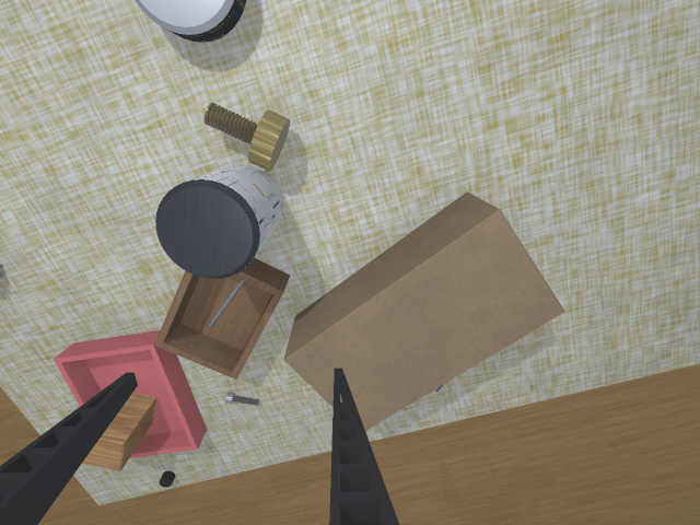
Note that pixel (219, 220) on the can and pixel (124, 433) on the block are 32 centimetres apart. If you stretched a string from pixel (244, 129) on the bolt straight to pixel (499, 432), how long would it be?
202.5 centimetres
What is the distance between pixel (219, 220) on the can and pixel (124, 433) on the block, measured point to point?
32 centimetres
